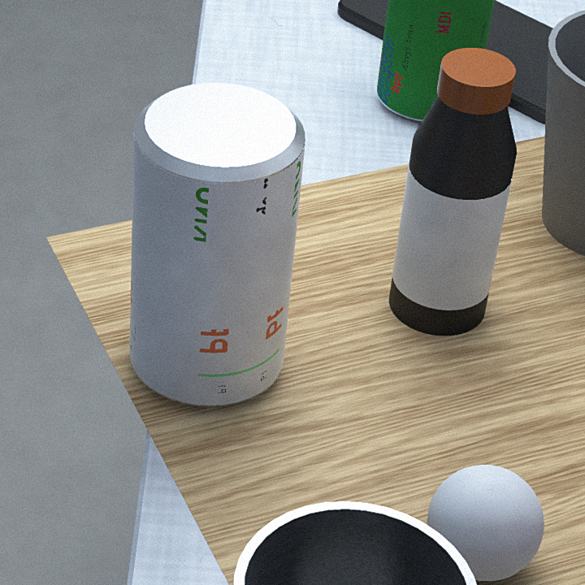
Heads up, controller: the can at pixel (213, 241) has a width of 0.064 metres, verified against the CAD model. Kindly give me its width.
I'll go with the given 0.064 metres.
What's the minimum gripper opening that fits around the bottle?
0.042 metres wide.
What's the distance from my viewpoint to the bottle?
The camera is 0.671 metres from the bottle.
